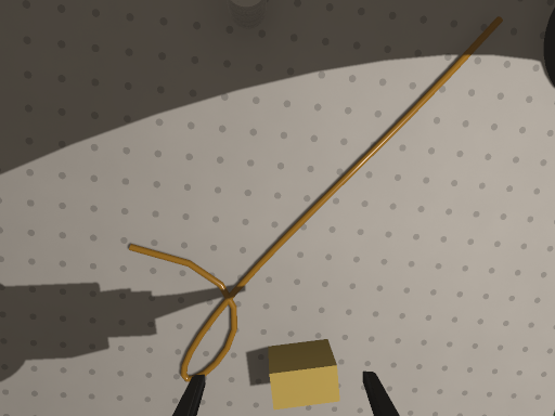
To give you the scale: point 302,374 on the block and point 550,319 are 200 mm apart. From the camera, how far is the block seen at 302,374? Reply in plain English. That's 239 mm.
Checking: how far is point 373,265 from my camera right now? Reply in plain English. Depth: 262 mm.
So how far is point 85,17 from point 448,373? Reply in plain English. Straight line: 360 mm.
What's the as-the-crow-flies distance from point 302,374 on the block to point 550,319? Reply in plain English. 200 mm
